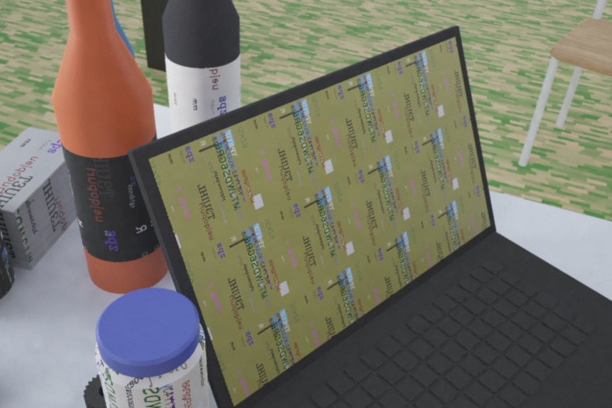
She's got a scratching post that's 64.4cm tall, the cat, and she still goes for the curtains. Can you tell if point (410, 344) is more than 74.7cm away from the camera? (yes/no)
no
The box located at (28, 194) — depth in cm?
56.9cm
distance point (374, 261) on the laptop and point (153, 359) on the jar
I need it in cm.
24cm
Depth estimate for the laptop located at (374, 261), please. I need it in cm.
55cm
